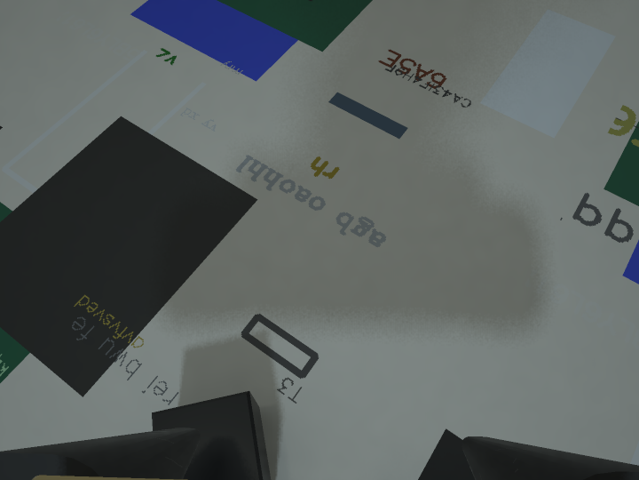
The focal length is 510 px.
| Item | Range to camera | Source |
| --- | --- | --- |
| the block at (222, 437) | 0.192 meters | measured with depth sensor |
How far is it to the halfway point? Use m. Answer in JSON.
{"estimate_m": 0.096}

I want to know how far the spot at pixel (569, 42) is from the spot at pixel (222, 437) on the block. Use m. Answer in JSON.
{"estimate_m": 0.332}

